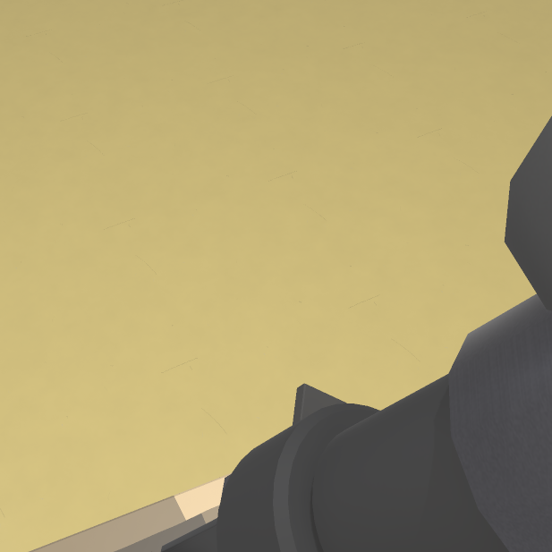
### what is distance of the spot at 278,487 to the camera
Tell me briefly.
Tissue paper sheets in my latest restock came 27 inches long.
Depth: 8.6 inches.

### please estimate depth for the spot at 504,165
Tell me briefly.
About 72.2 inches.

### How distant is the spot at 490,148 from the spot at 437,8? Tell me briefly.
23.8 inches or so.

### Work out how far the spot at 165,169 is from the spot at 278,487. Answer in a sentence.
I get 63.8 inches.

